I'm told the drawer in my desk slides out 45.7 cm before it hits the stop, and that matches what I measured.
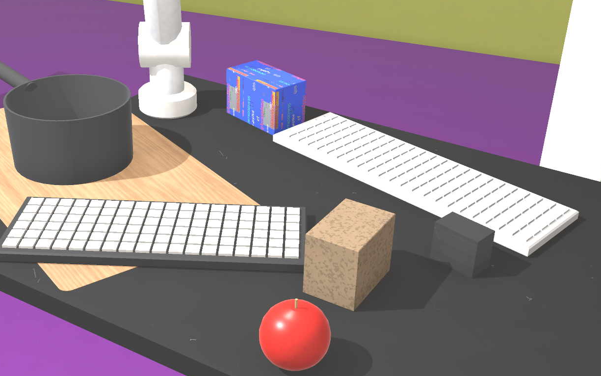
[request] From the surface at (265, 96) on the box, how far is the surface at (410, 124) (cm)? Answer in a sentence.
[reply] The 3D distance between the surface at (265, 96) on the box and the surface at (410, 124) comes to 214.1 cm.
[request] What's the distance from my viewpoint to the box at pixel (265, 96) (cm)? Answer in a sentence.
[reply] The camera depth at the box at pixel (265, 96) is 122.4 cm.
